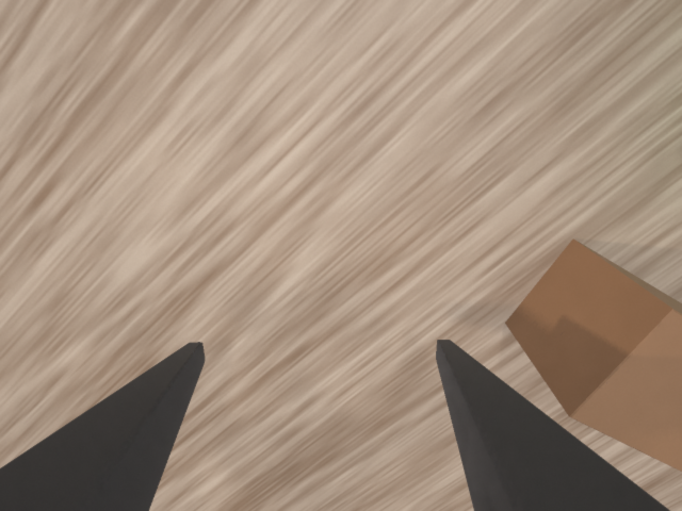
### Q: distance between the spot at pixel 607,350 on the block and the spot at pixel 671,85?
Approx. 108 mm

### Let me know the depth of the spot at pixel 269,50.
Approx. 168 mm

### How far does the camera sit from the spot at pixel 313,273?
Approx. 204 mm

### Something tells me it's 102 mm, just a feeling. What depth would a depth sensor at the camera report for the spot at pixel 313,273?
Approx. 204 mm

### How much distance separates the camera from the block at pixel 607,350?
Approx. 156 mm

